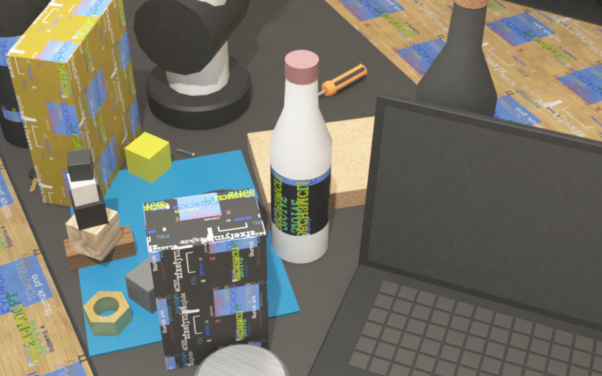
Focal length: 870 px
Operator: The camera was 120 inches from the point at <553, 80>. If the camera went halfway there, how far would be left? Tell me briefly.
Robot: That would be 60 inches.
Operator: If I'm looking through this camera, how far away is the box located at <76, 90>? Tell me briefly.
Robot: The depth is 45.4 inches.
